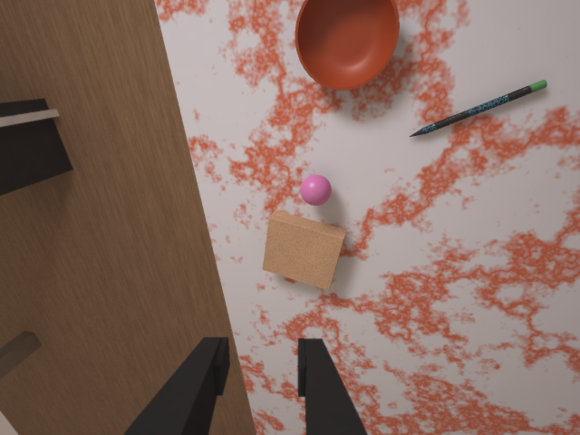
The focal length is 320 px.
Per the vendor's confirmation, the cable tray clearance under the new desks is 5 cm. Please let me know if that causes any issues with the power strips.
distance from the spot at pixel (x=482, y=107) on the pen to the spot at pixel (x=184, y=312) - 212.2 cm
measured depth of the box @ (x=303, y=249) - 44.6 cm
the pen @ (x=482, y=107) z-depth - 32.7 cm
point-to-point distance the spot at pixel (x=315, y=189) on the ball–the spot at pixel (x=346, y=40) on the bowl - 16.4 cm
